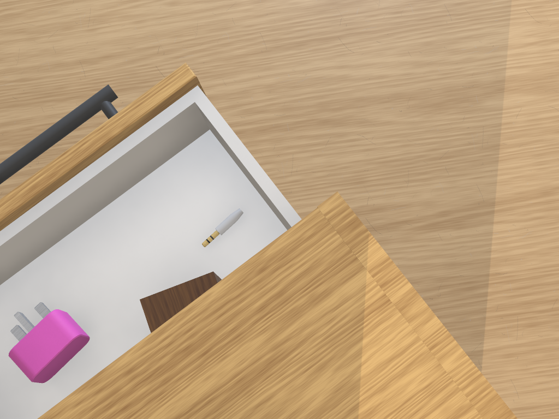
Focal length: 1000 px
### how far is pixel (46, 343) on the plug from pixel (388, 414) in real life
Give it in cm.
23

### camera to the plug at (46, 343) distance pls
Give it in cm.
64.8

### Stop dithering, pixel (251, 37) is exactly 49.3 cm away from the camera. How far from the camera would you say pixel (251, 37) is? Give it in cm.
49.3

